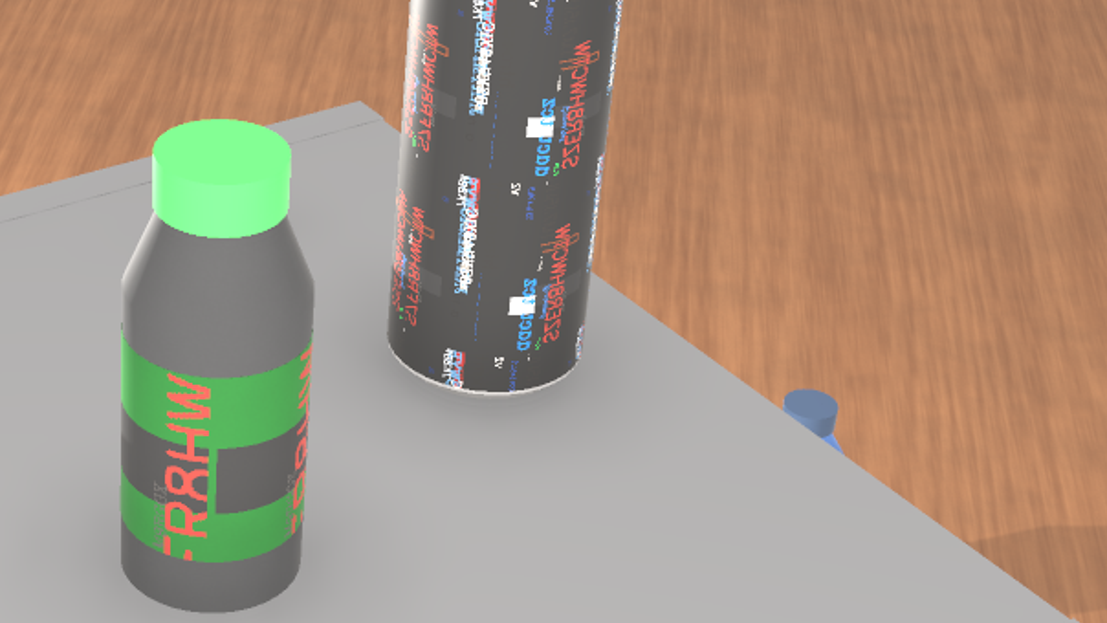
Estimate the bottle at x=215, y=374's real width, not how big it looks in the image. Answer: 4.2 centimetres
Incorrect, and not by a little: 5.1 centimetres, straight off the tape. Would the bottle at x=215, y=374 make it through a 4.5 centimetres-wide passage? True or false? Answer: false
